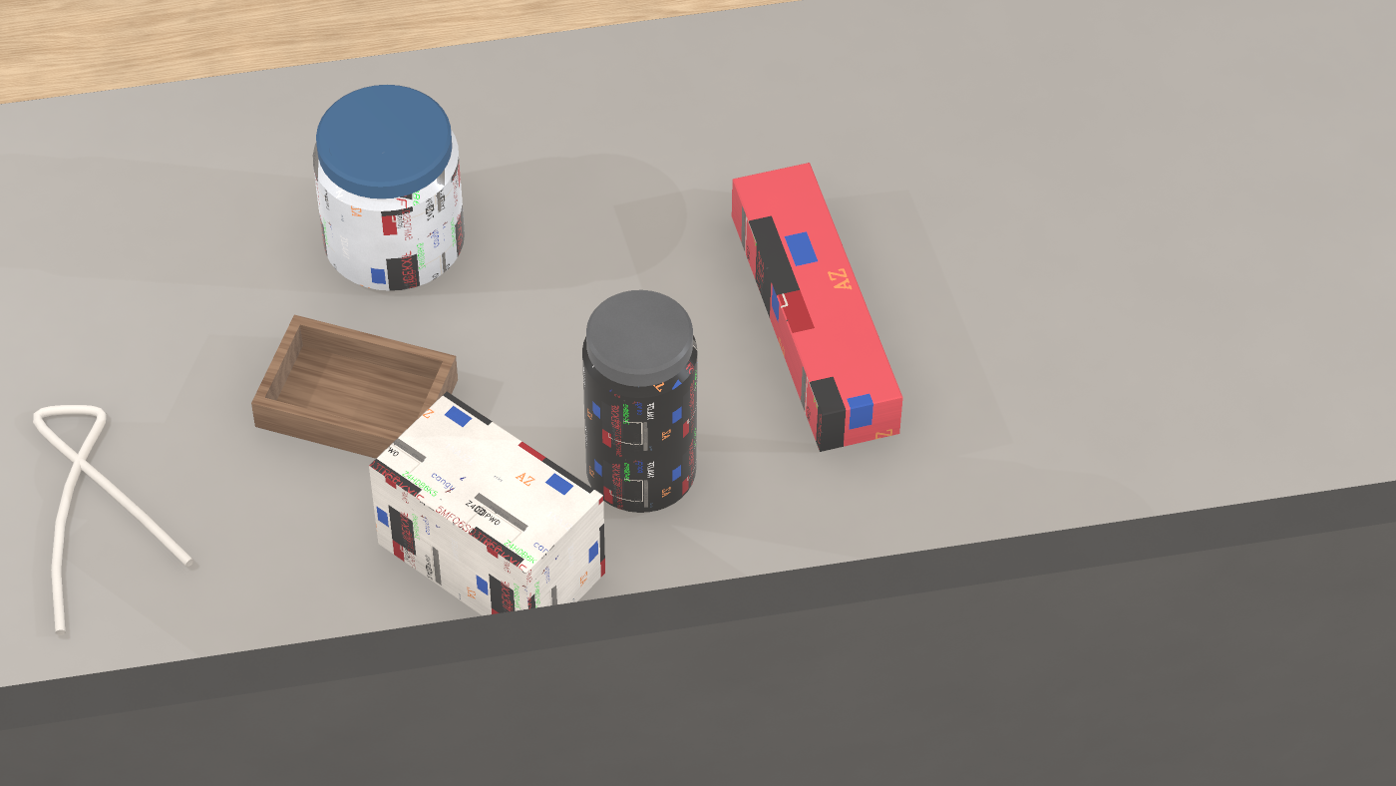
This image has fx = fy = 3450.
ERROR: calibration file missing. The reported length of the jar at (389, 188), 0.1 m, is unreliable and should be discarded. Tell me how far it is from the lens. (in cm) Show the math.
True span ~ 12.4 cm
Edge pixels: (380, 84), (396, 289)
Apparent span = sqrt((396 - 380)**2 + (289 - 84)**2) = 206 px
Distance = focal length * true span / apparent span = 3450 * 12.4 / 206 = 207.7 cm
